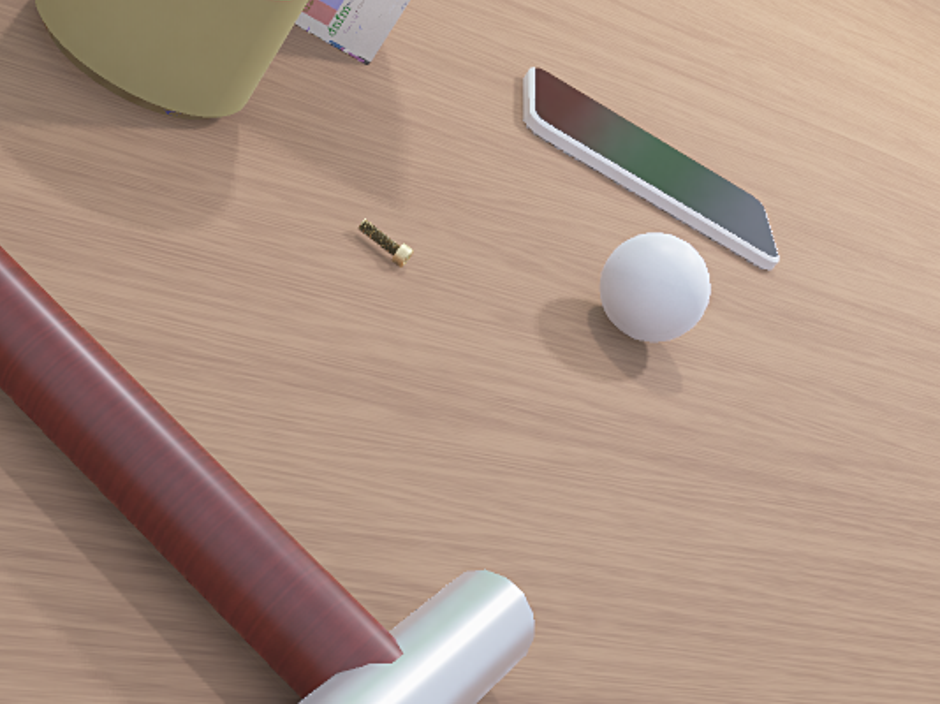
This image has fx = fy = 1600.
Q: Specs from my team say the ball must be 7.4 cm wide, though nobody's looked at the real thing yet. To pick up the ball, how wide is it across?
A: About 4.1 cm across.
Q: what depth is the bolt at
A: The depth is 57.1 cm.
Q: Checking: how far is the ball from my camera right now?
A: Approximately 60.6 cm.
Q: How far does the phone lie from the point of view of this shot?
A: It's about 77.3 cm away.
